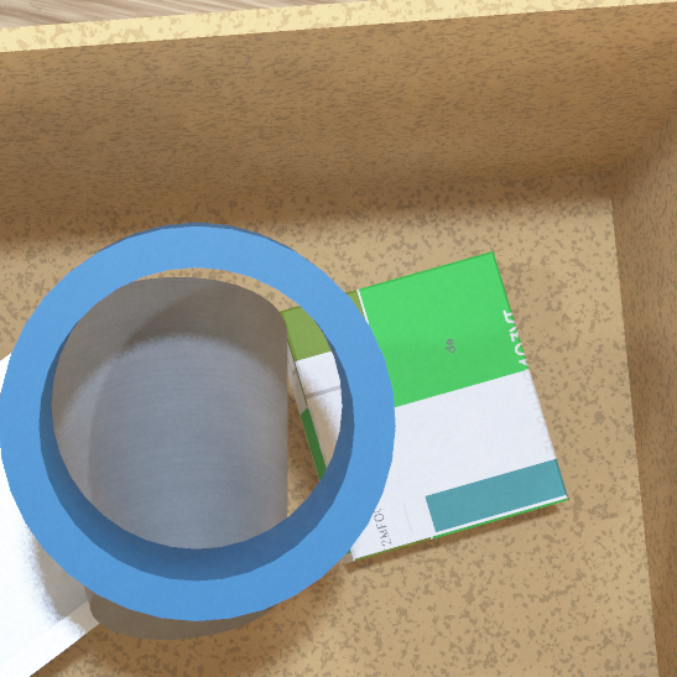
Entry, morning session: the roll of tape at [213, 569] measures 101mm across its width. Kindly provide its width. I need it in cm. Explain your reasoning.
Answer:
Actual size ≈ 10.1 cm (given)
No estimate is needed, so the answer is 10.1 cm.
